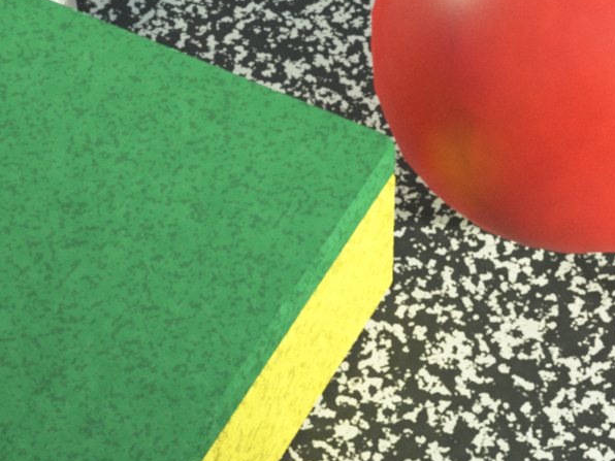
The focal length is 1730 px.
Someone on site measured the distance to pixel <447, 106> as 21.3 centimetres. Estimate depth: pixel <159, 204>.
21.1 centimetres
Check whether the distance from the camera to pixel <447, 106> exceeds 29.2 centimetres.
no
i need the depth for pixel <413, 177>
25.1 centimetres
